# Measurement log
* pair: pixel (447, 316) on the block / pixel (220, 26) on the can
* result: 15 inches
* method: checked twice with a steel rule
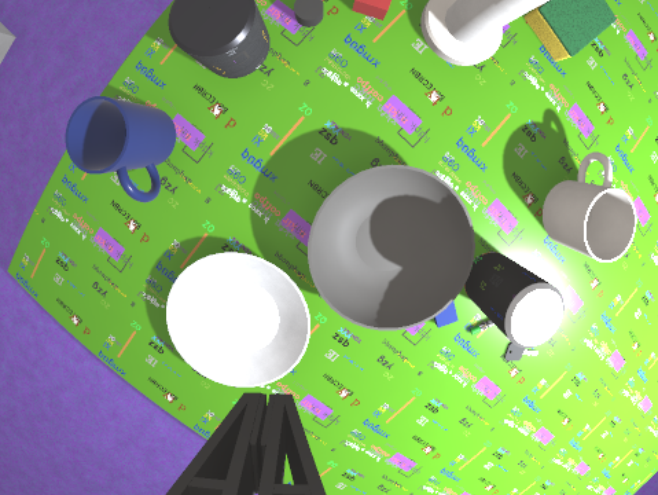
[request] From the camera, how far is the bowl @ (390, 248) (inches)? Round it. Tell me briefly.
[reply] 17 inches.
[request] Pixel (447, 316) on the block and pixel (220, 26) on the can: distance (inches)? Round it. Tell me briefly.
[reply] It comes to 15 inches.
